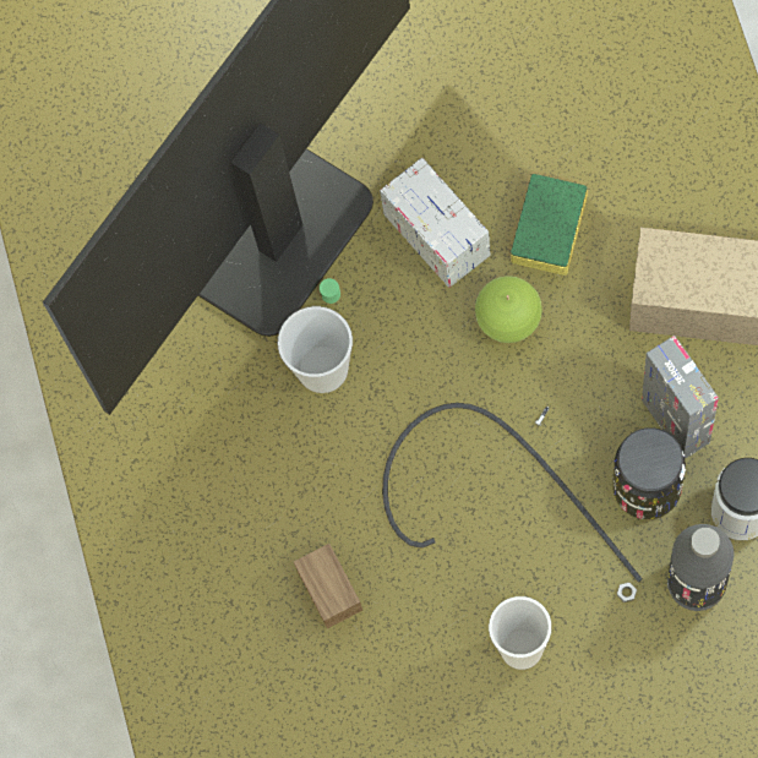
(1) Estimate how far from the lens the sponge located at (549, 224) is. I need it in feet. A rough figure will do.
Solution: 10 ft
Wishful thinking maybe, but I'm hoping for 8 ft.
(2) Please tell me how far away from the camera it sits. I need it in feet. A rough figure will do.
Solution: 10 ft
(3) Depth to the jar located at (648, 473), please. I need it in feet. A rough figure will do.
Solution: 10 ft
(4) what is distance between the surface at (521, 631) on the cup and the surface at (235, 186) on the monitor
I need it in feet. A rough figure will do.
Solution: 2 ft
